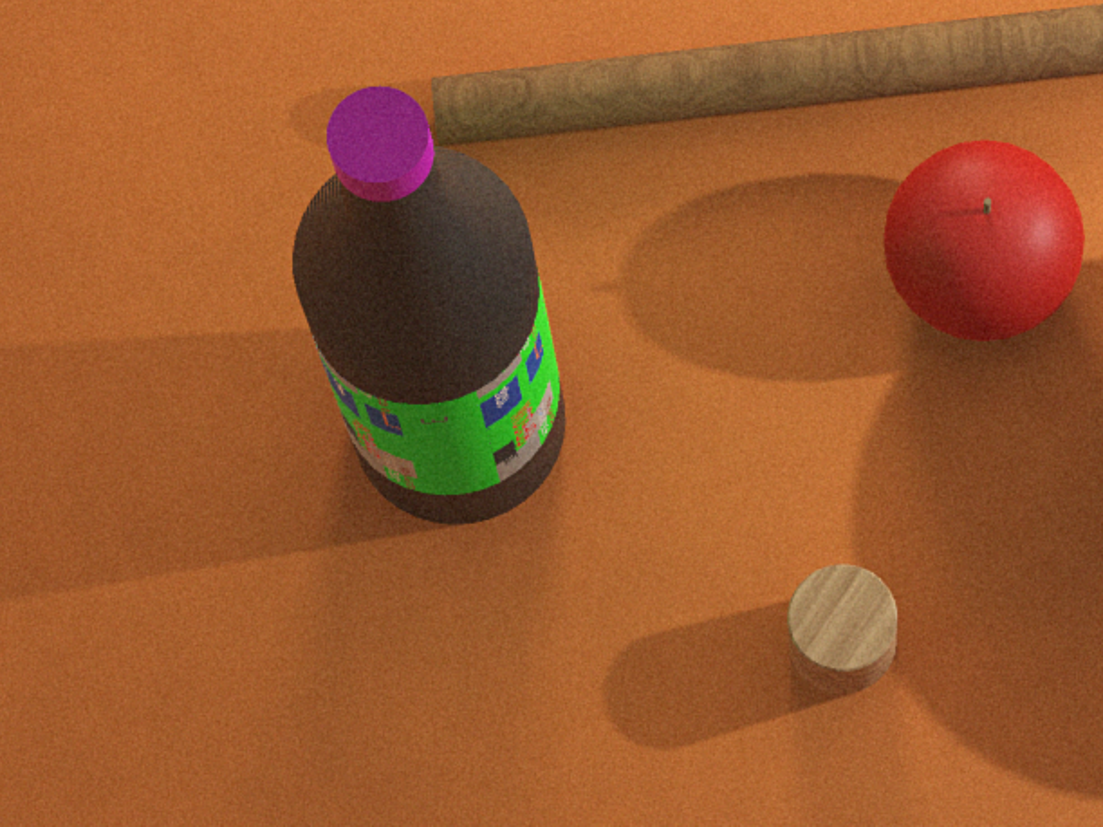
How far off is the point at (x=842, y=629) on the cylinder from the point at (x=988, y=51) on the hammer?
About 0.22 meters.
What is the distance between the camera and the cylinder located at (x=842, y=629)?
About 1.54 meters.
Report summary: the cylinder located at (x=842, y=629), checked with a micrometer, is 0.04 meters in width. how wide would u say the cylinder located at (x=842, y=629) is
0.04 meters.
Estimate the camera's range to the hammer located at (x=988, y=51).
About 1.75 meters.
